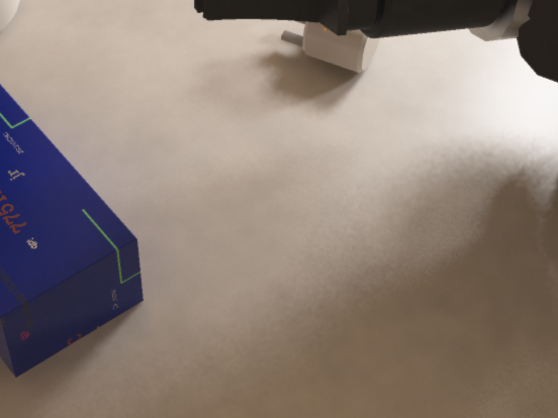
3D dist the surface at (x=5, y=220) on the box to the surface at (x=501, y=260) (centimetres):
31
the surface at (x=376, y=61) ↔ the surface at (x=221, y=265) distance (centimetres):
21
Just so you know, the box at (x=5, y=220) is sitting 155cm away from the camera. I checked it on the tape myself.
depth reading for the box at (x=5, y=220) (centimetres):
155
